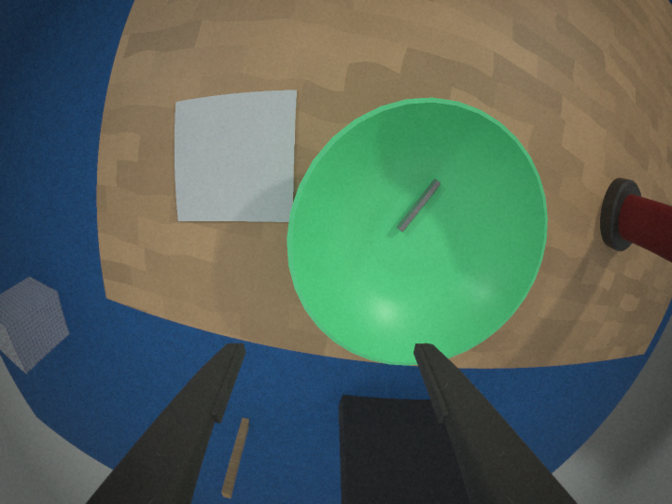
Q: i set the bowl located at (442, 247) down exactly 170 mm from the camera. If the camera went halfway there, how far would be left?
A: 85 mm
